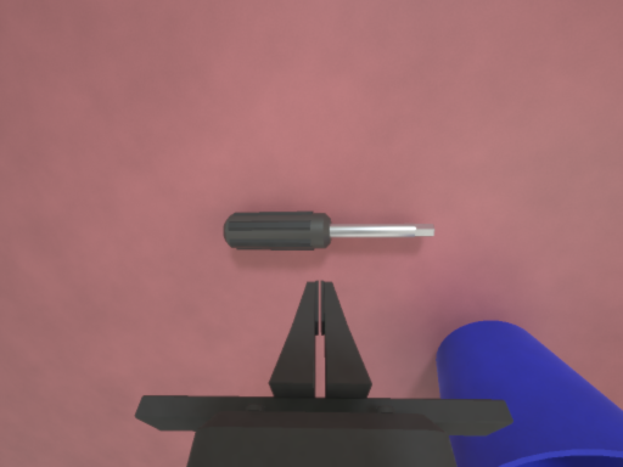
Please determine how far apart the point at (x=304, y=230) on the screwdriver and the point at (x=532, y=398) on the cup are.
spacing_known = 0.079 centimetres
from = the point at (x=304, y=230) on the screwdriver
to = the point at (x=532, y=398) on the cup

0.079 centimetres can't be right. It looks like about 12.5 centimetres.

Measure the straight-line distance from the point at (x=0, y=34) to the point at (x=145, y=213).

about 12.5 centimetres

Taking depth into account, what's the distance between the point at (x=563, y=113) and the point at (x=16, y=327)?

about 42.8 centimetres

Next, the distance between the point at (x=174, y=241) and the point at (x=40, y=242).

about 11.2 centimetres

